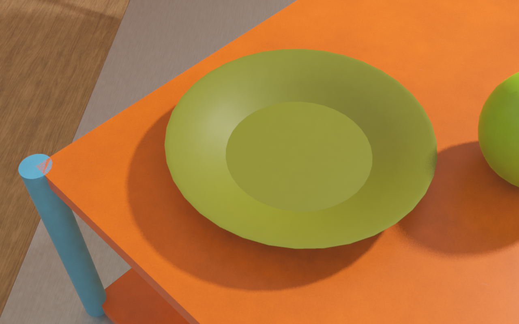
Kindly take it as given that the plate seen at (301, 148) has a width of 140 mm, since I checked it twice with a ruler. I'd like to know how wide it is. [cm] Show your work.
Physical size = 14.0 cm (from the question)
There's nothing to calculate: the width is 14.0 cm.
